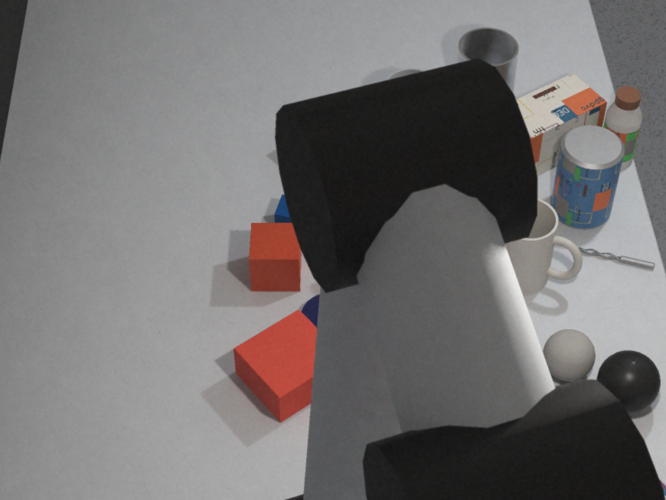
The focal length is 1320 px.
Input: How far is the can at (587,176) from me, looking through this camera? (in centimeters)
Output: Approximately 153.1 centimetres.
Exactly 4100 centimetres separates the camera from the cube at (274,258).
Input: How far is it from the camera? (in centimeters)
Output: 4100 centimetres can't be right. It looks like about 149.7 centimetres.
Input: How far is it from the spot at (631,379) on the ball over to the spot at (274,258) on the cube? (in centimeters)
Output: Approximately 41.6 centimetres.
